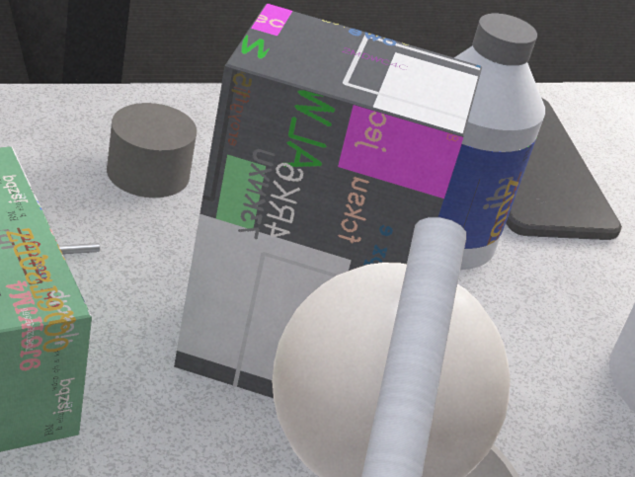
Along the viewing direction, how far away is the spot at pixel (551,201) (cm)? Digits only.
70.7
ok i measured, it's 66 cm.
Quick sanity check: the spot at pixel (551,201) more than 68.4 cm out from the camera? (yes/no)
No
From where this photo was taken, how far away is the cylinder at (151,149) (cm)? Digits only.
58.6
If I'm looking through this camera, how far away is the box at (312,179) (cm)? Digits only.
44
